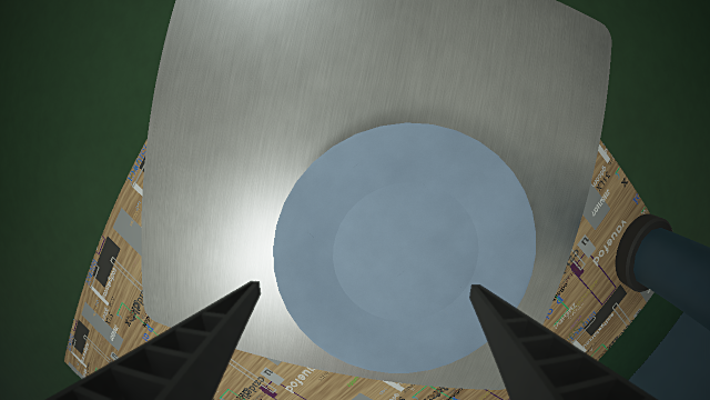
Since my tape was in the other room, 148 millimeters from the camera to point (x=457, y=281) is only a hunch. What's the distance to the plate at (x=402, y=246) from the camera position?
Around 292 millimeters.
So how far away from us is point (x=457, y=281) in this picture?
That's 297 millimeters.
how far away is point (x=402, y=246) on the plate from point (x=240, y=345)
Roughly 203 millimeters.
